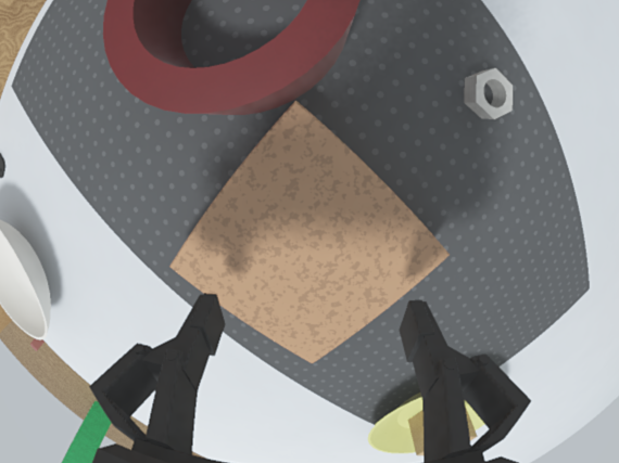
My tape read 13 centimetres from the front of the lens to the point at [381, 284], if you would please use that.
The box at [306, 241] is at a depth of 12.2 centimetres.
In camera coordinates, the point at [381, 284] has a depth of 13 centimetres.
